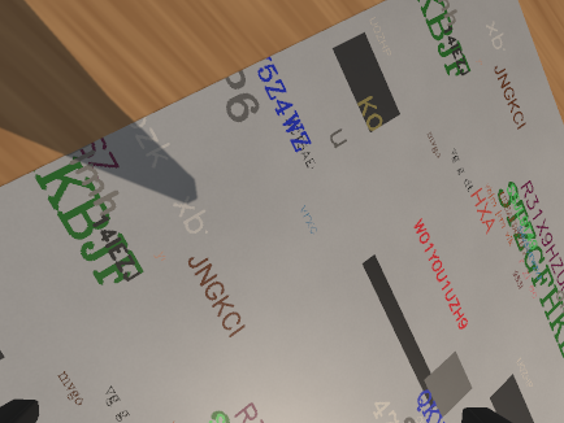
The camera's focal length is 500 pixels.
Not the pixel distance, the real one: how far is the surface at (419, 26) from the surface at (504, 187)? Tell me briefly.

Approximately 2.9 inches.

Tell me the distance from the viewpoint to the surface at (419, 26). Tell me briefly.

Somewhere near 7.4 inches.

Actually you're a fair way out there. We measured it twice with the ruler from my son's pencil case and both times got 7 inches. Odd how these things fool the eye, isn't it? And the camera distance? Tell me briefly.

7 inches.

